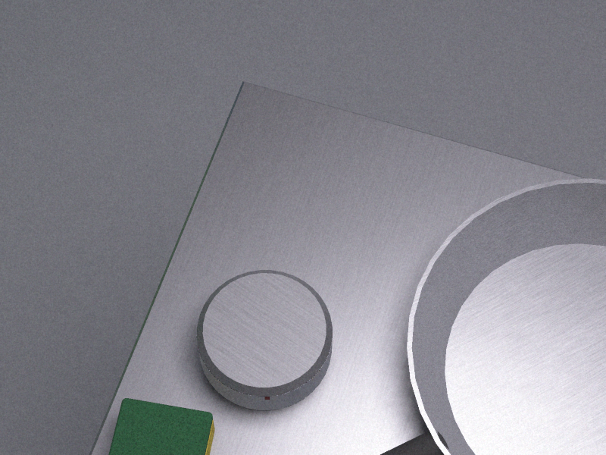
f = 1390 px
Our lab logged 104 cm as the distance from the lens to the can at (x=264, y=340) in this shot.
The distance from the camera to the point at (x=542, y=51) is 210 cm.
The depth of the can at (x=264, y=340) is 104 cm.
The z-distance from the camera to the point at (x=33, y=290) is 192 cm.
